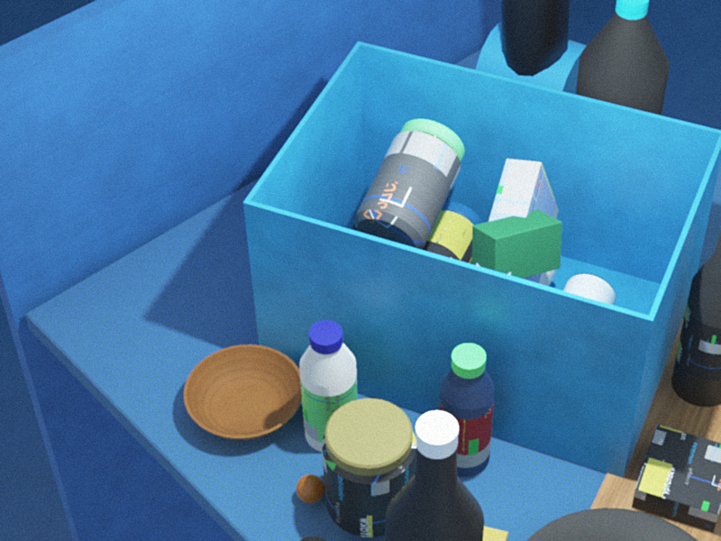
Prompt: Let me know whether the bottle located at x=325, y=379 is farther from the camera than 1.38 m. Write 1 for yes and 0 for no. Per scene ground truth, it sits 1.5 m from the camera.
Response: 1

